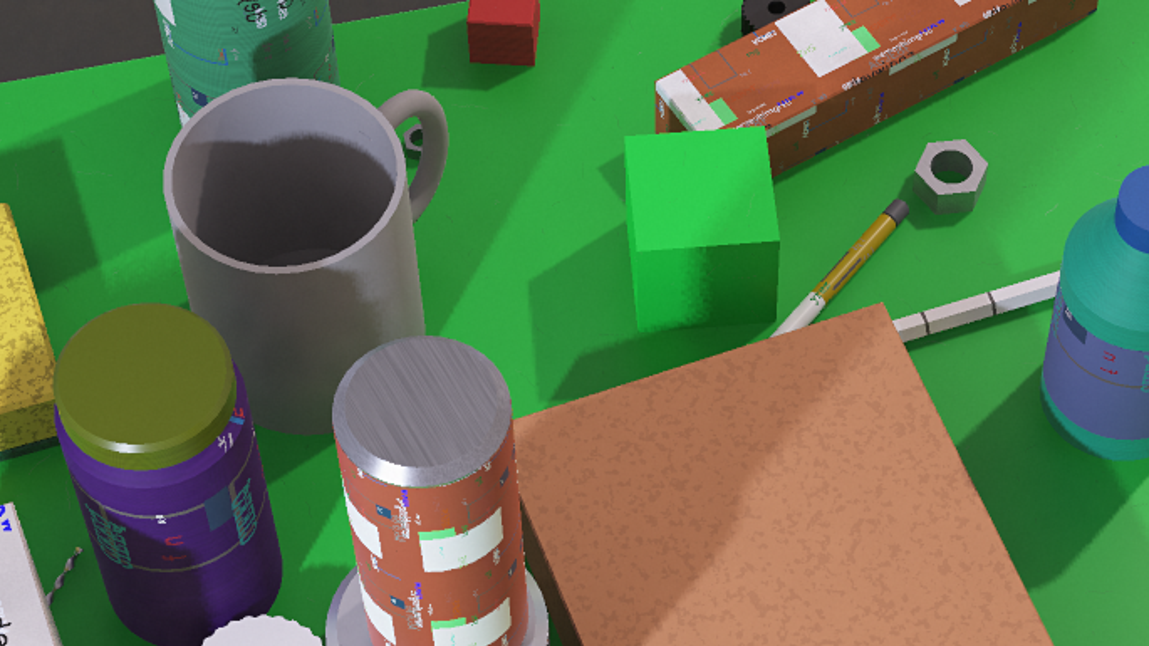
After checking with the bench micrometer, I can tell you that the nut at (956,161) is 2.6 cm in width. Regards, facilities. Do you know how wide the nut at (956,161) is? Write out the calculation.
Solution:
Physical span ≈ 2.6 cm (your figure)
Answer: 2.6 cm
